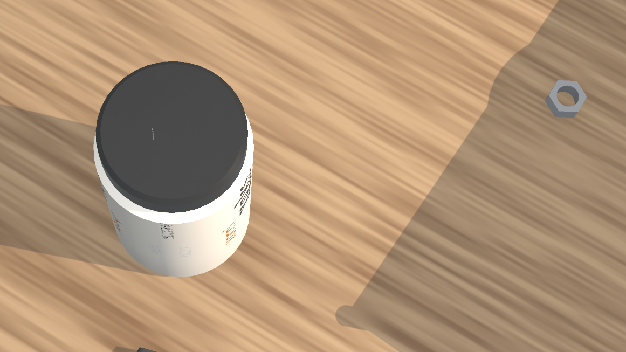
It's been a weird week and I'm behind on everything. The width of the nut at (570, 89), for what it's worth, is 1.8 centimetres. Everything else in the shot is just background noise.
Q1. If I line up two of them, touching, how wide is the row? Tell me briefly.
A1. That would be 3.6 centimetres.

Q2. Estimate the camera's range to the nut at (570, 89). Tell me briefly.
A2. Relative to the camera, the nut at (570, 89) sits at a depth of 71 centimetres.

